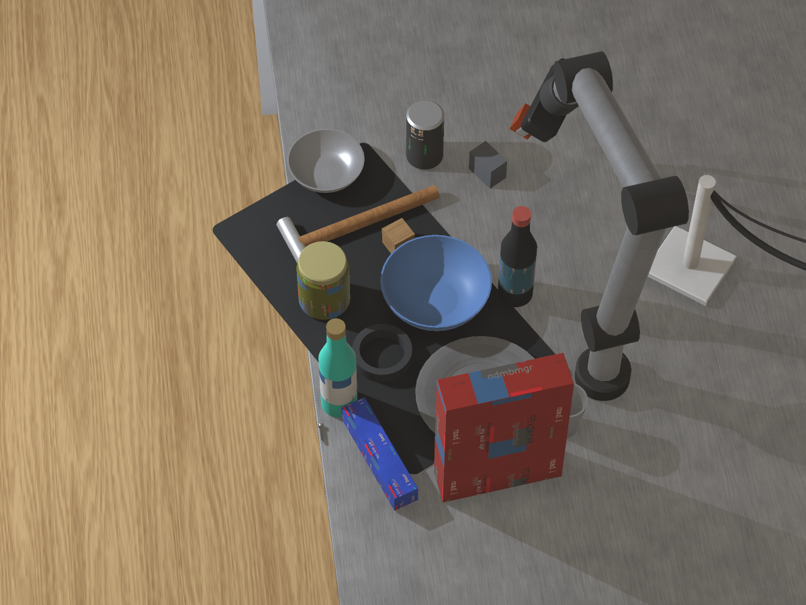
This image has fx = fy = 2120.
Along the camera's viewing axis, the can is 3.67 metres out.
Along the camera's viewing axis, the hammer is 3.67 metres out.
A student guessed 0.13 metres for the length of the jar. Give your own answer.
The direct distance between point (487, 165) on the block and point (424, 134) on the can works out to 0.13 metres.
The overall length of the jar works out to 0.14 metres.
